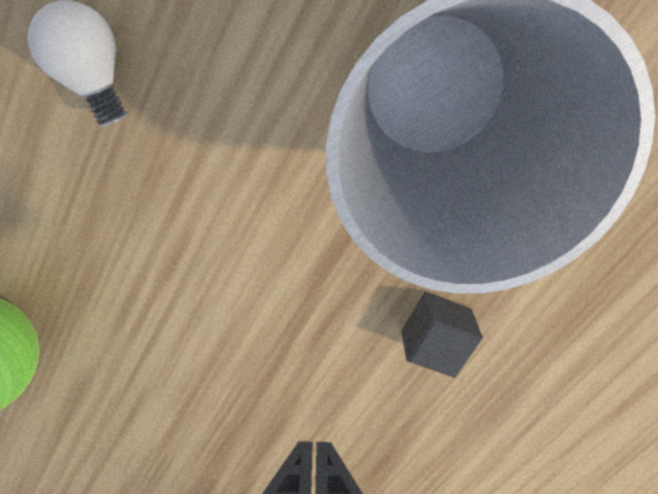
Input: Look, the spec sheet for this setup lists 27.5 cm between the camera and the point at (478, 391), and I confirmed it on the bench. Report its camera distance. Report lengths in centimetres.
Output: 27.5 cm
